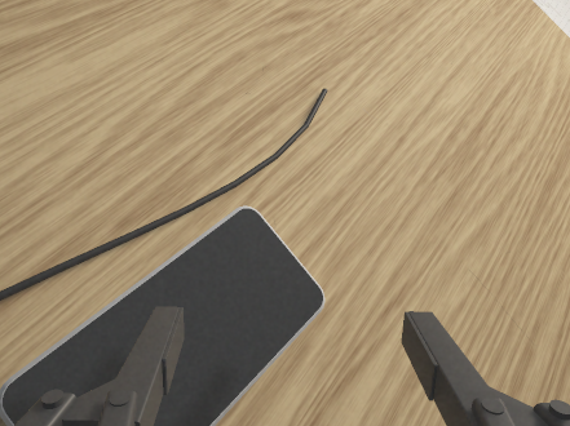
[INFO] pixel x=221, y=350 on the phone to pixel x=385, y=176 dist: 0.162 metres
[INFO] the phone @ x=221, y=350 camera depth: 0.215 metres
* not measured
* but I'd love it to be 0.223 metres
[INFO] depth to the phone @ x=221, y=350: 0.215 metres
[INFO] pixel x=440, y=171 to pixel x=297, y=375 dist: 0.183 metres
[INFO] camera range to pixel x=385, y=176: 0.313 metres
